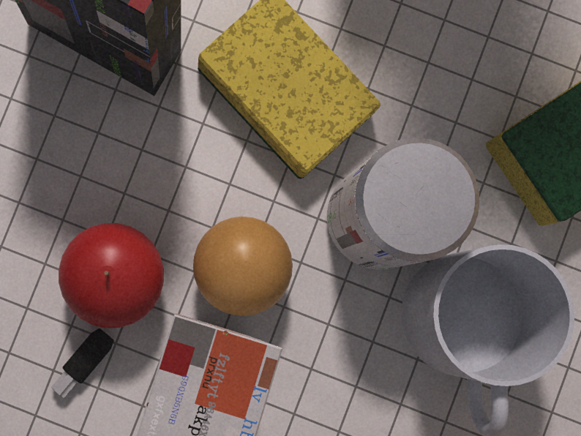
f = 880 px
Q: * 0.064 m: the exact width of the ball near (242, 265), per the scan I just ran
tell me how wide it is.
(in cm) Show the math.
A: Actual size ≈ 6.4 cm (given)
There's nothing to calculate: the width is 6.4 cm.
